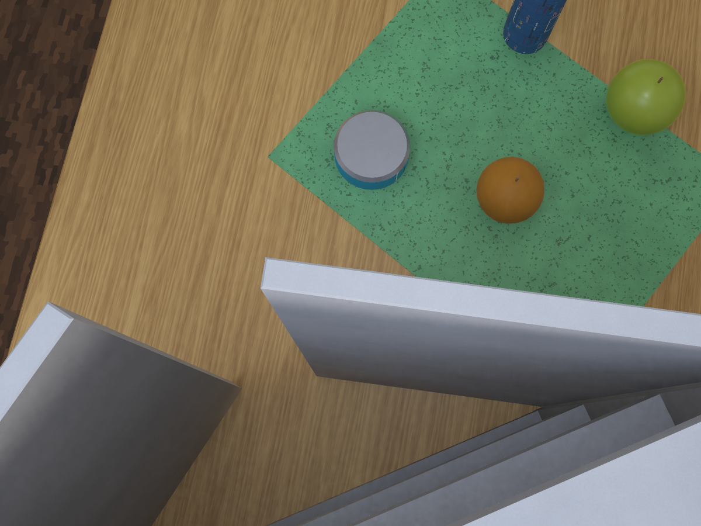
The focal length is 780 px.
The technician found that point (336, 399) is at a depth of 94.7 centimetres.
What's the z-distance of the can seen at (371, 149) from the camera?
97.3 centimetres.
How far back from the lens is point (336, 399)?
94.7 centimetres.
